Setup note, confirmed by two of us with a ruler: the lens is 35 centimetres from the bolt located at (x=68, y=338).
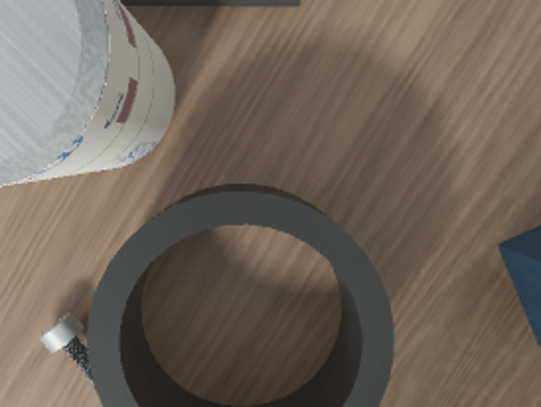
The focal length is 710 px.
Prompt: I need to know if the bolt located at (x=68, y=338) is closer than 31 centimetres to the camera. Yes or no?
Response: No.

